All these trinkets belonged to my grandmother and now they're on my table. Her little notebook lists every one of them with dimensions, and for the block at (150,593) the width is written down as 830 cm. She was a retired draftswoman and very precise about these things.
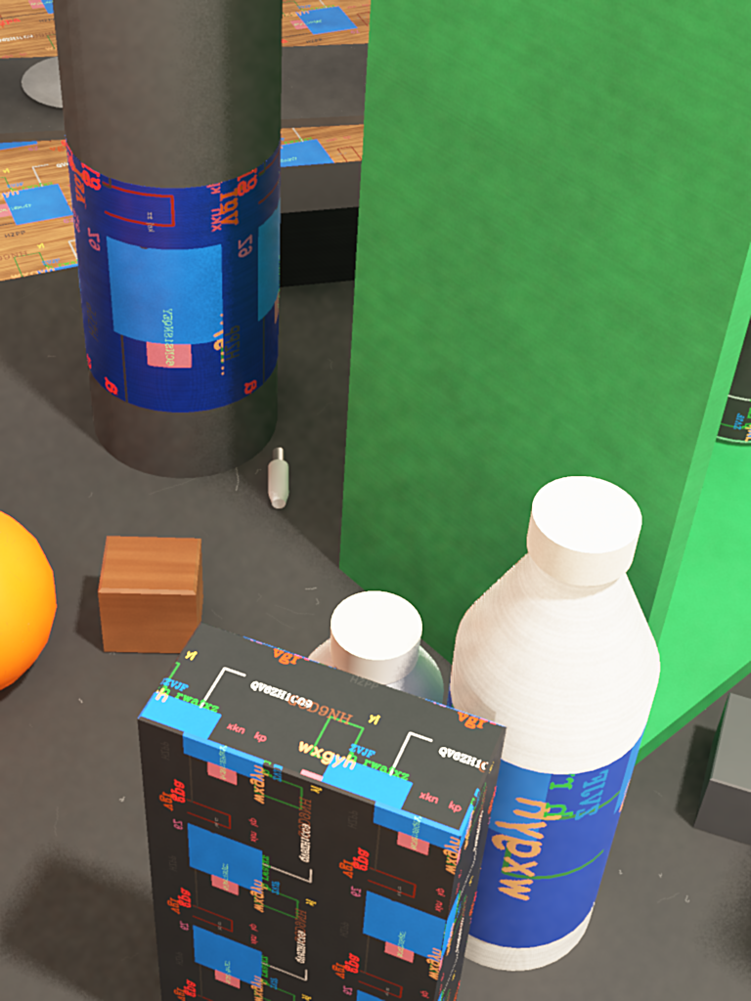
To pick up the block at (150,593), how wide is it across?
That 830 cm doesn't fit this picture. I'd estimate 4.2 cm.
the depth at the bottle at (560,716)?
Its depth is about 43.4 cm.
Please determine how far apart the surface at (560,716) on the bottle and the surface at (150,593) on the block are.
Somewhere around 21.7 cm.
